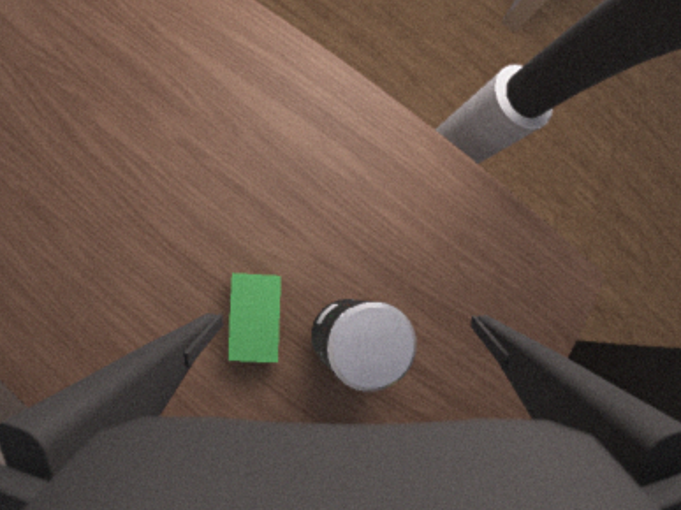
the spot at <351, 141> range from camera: 47 centimeters.
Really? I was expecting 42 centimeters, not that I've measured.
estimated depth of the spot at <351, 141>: 47 centimeters.
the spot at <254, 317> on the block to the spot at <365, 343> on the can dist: 12 centimeters.
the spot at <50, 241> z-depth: 40 centimeters.
